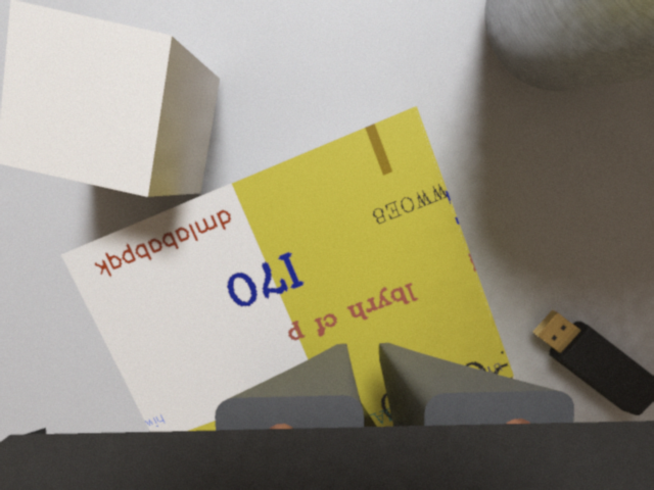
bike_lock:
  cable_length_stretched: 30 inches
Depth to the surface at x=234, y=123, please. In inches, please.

6 inches

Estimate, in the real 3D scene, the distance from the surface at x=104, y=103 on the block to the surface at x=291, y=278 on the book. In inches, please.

3 inches

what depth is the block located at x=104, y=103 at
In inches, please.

4 inches

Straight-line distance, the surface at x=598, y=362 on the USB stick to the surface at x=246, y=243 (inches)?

6 inches

